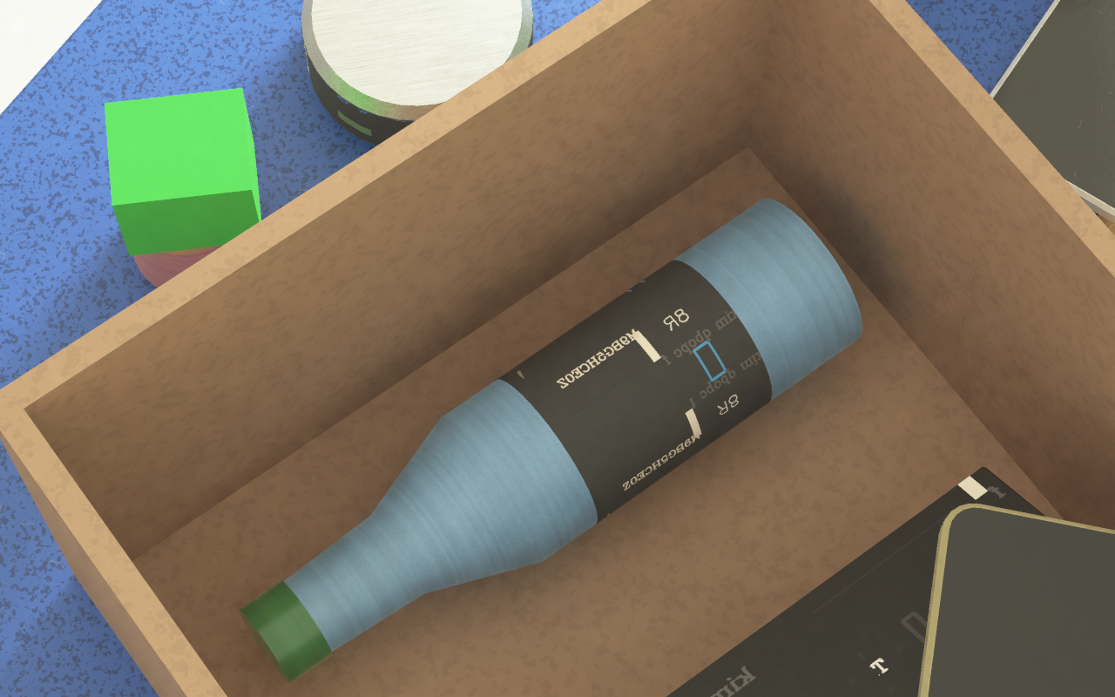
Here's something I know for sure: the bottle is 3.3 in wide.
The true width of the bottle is 3.3 in.
